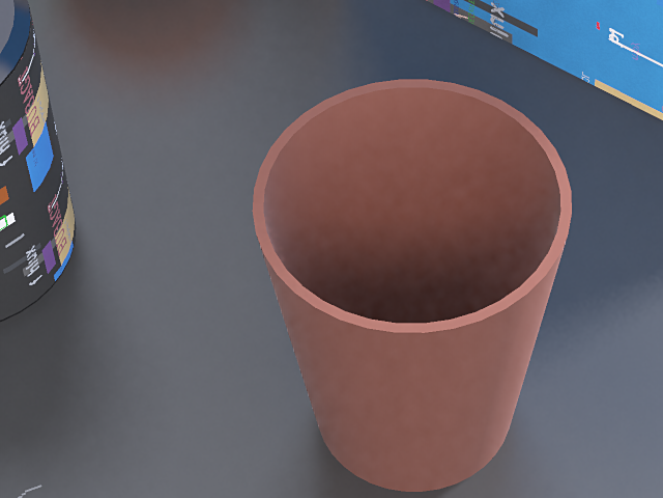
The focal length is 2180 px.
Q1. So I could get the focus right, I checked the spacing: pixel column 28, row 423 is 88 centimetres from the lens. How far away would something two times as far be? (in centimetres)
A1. 176 cm.

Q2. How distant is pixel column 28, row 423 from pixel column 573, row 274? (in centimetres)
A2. ~23.4 cm.

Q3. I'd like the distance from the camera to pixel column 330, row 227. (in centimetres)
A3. ~83.6 cm.

